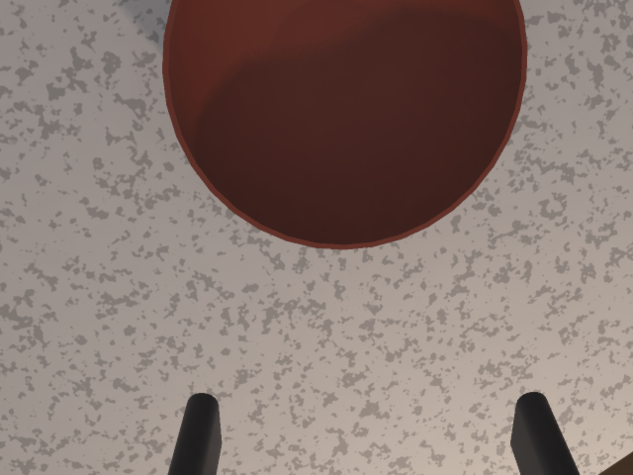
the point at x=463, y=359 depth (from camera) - 49.6 cm
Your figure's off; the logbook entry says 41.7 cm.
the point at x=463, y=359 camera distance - 41.7 cm
